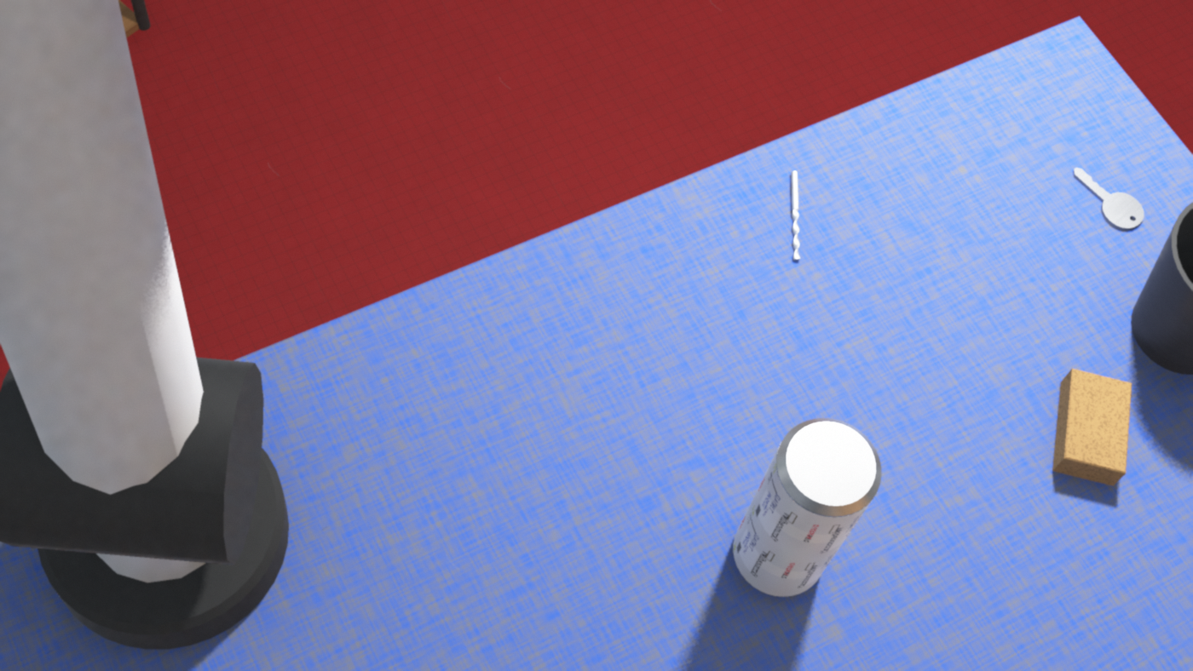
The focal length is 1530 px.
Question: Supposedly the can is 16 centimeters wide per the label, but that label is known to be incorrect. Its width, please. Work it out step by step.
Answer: Distance ≈ 77.3 cm
Edge pixels: (763, 479), (847, 535)
Size in the image = √((847 − 763)² + (535 − 479)²) = 101 px
Real size = distance × size in the image ÷ focal length = 77.3 × 101 ÷ 1530 = 5.1 cm
